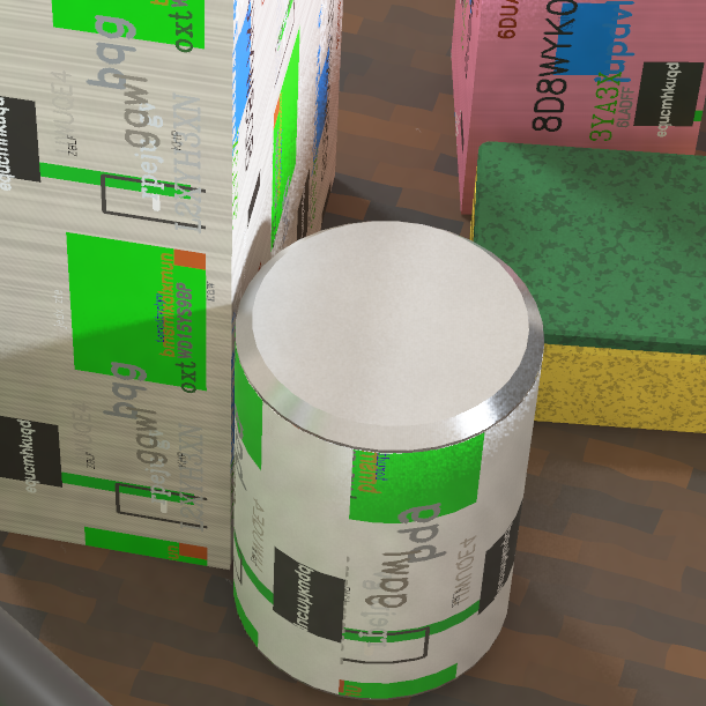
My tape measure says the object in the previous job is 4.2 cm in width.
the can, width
I'd say 7.1 cm.
